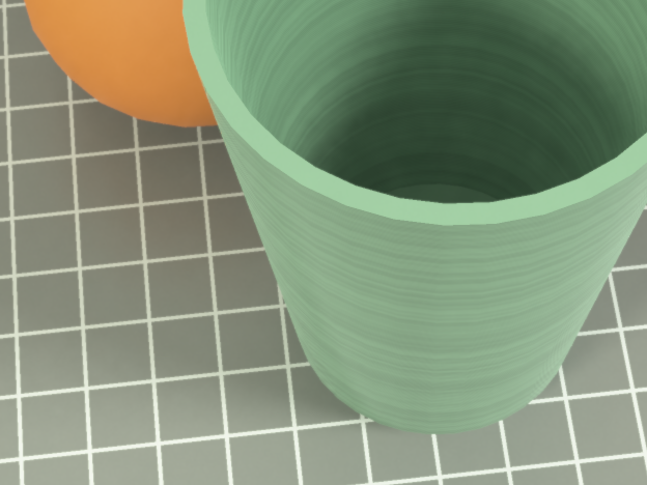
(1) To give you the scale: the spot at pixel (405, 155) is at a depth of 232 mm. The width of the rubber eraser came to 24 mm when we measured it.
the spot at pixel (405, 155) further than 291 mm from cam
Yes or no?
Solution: no
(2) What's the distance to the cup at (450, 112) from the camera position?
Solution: 225 mm
